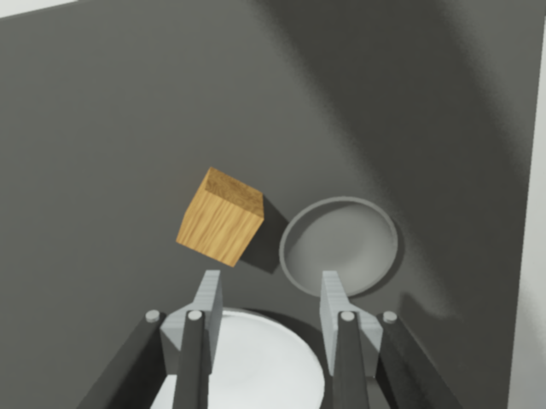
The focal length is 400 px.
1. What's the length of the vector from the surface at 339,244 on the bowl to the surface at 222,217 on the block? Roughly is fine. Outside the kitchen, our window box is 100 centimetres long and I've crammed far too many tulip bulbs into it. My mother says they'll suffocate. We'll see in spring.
10 centimetres.
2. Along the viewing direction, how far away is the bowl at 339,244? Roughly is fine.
30 centimetres.
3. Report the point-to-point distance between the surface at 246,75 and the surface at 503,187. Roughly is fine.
21 centimetres.
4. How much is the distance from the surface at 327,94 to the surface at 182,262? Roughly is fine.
17 centimetres.
